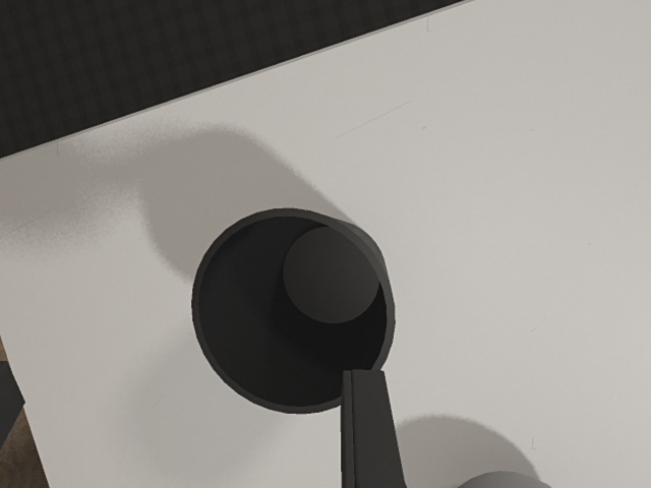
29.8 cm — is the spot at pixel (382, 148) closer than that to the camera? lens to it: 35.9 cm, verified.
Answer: No
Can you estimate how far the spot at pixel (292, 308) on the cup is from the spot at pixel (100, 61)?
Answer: Approx. 154.2 cm
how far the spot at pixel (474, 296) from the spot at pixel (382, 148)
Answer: Approx. 11 cm
